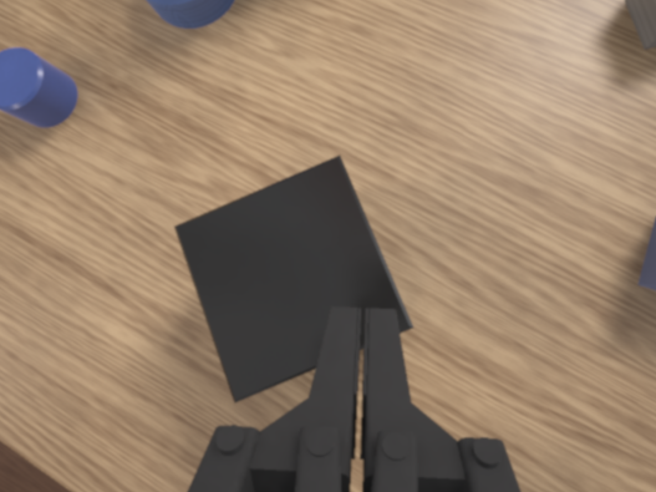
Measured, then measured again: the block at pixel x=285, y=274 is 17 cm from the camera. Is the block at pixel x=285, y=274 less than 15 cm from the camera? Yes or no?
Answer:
no
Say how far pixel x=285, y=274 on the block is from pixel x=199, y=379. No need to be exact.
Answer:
about 12 cm
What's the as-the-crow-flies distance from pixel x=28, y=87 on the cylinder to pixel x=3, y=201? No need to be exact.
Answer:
about 8 cm
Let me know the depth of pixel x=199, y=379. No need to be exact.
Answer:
about 25 cm
